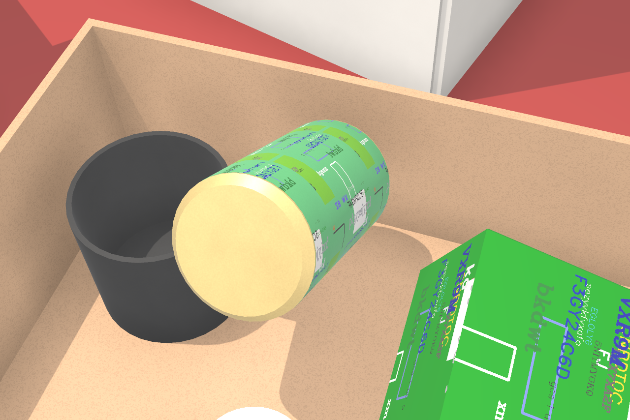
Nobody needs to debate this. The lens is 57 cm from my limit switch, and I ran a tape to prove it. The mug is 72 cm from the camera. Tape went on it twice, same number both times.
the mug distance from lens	72 cm
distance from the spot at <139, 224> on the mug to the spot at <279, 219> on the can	28 cm
